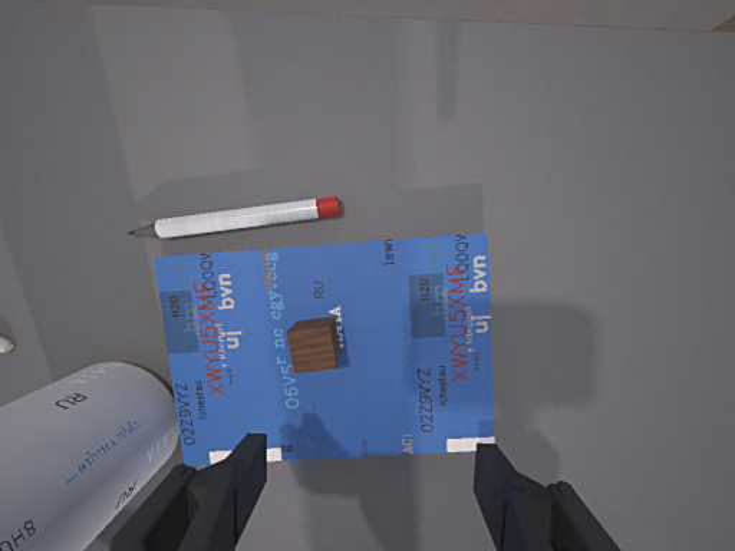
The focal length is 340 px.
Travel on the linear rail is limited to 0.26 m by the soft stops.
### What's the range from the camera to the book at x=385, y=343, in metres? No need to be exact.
I'd say 0.19 m.

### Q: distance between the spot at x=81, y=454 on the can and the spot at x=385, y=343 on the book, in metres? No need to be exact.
Just about 0.14 m.

